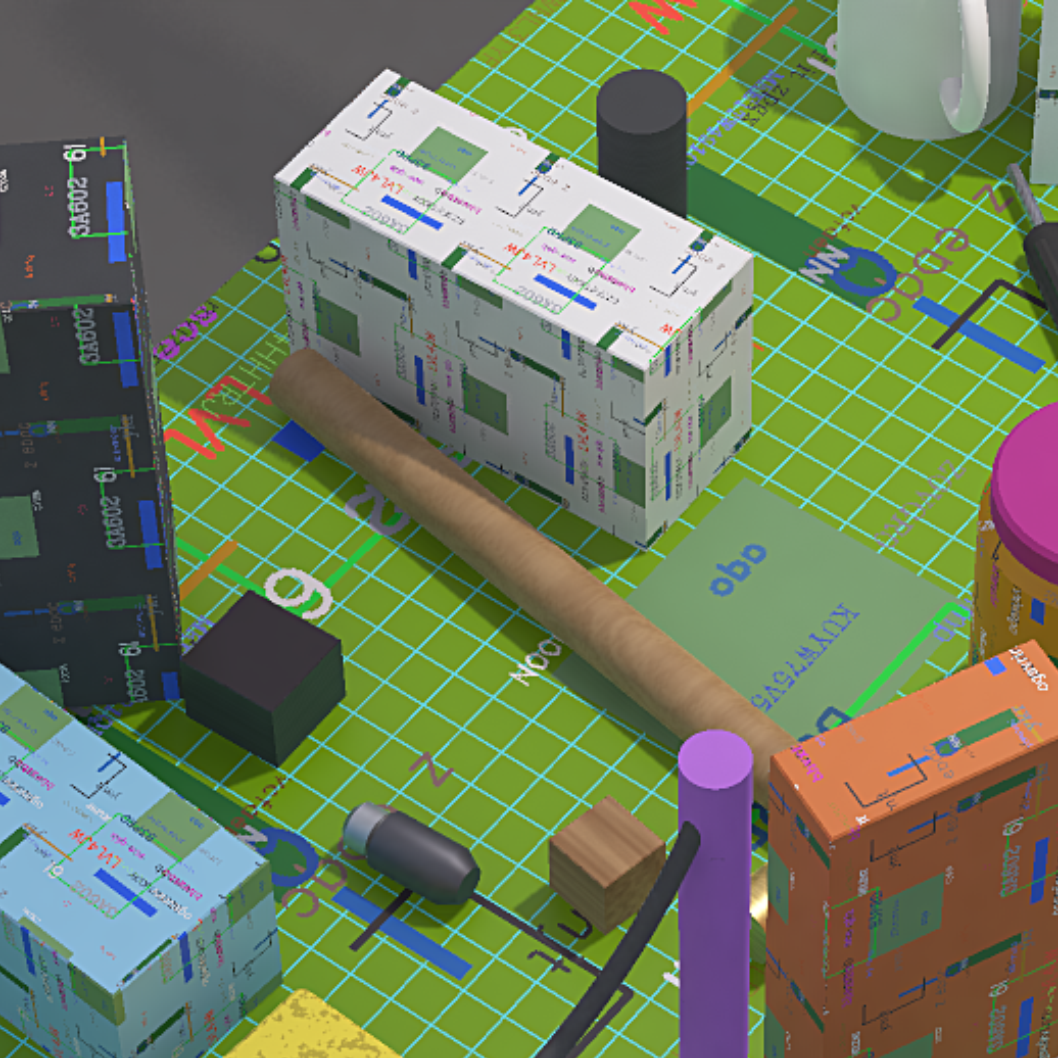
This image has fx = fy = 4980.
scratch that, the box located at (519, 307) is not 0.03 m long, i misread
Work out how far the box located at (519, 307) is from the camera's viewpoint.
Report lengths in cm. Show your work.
True size ≈ 19.3 cm
Opposite edges: (275, 176), (750, 430)
Apparent size = sqrt((750 - 275)^2 + (430 - 176)^2) = 539 px
Distance from the camera = focal length * true size / apparent size = 4980 * 19.3 / 539 = 178.3 cm
